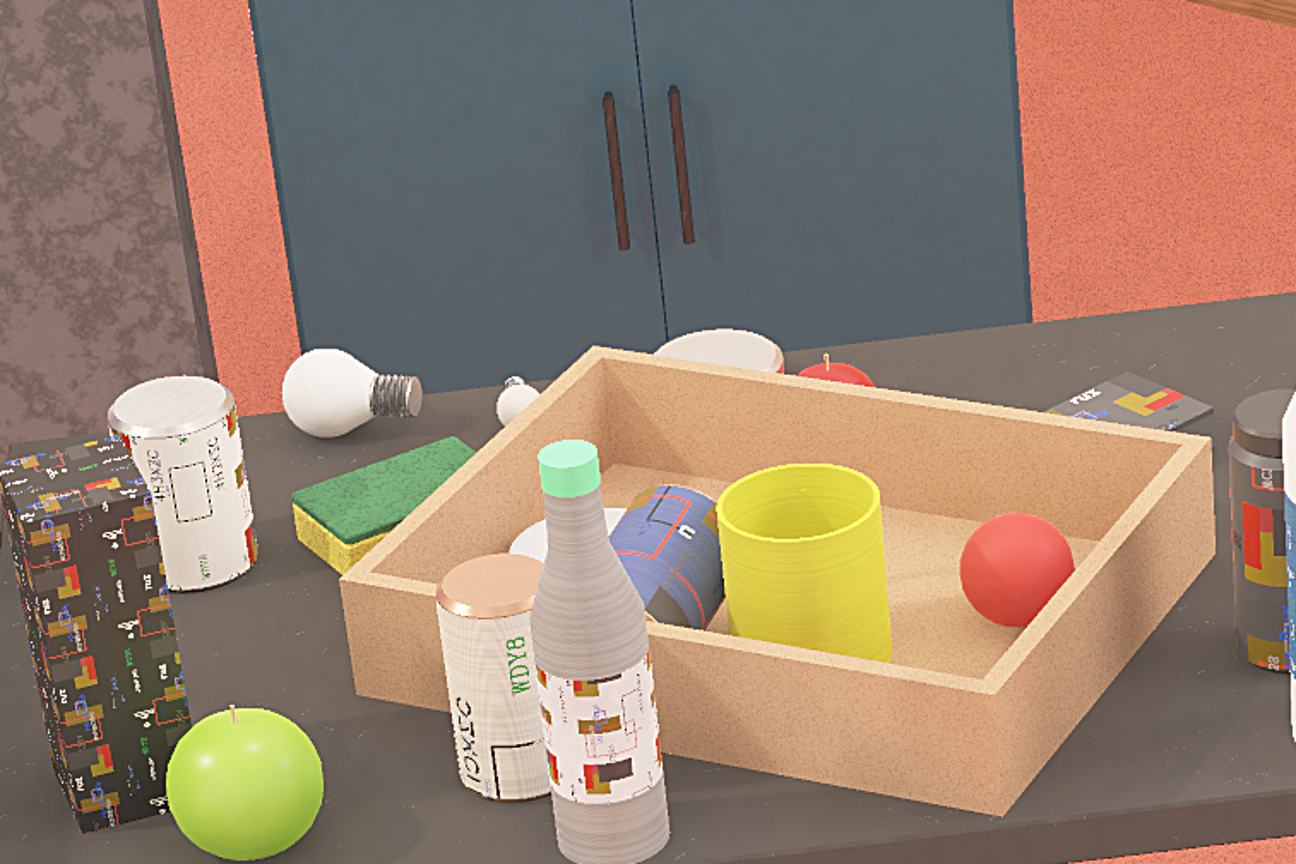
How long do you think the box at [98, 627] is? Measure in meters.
0.21 m
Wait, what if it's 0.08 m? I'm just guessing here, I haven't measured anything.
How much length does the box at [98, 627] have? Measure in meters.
0.21 m
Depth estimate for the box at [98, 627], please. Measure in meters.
2.54 m
